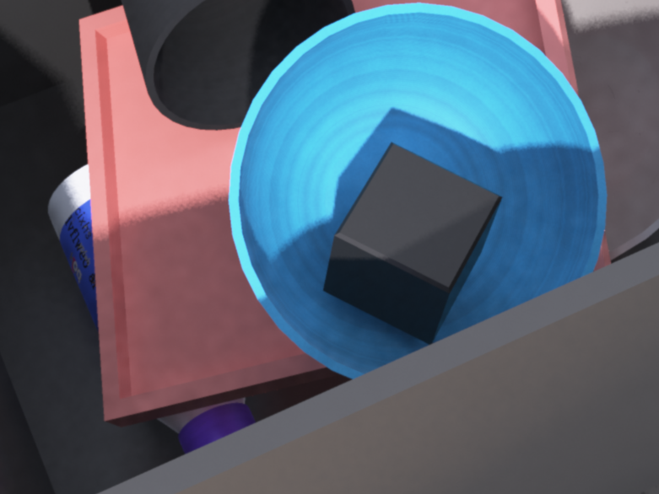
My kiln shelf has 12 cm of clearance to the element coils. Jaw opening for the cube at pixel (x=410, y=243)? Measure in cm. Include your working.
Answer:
Distance ≈ 49.4 cm
Endpoints: (349, 211), (469, 272)
Size in the image = sqrt((469 - 349)^2 + (272 - 211)^2) = 135 px
Focal length ≈ 1540 px
True size = distance * size in the image / focal length = 49.4 * 135 / 1540 = 4.3 cm
